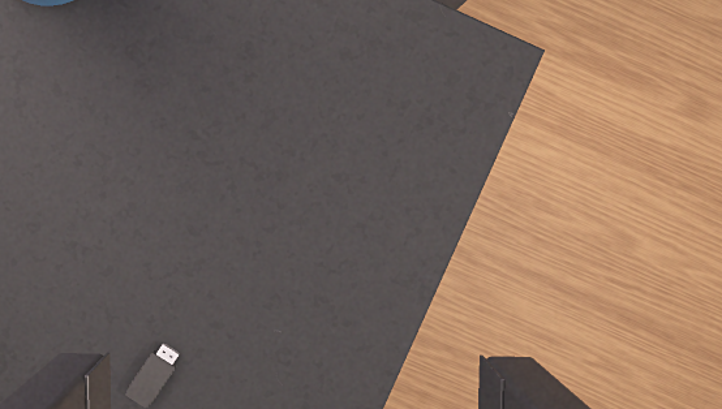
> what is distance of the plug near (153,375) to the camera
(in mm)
Approx. 406 millimeters
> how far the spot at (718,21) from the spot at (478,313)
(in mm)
Approx. 764 millimeters
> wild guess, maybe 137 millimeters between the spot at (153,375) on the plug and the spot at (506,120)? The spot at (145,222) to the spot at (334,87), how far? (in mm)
Approx. 168 millimeters
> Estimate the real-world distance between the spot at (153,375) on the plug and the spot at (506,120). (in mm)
Approx. 316 millimeters
